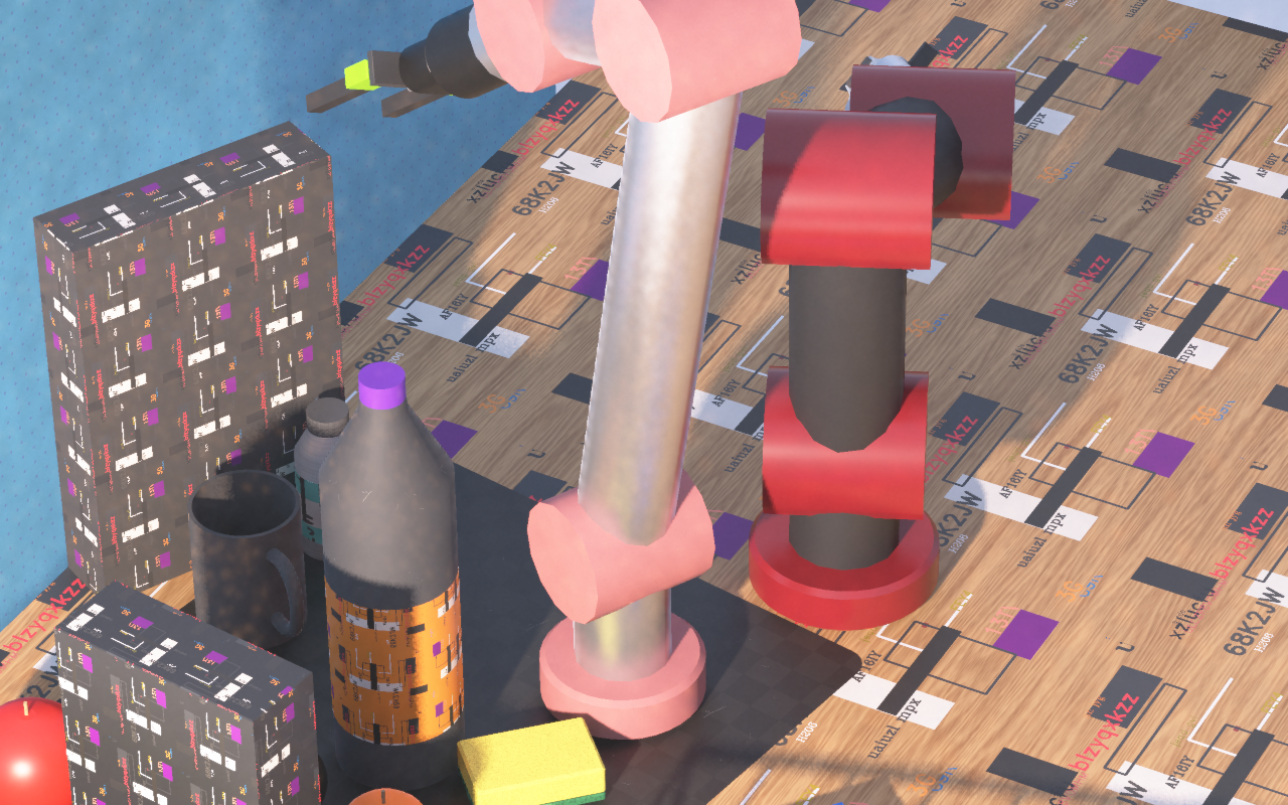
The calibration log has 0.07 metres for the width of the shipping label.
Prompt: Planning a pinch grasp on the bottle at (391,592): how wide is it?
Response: Roughly 0.09 metres

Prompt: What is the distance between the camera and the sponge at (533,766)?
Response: Roughly 3.22 metres

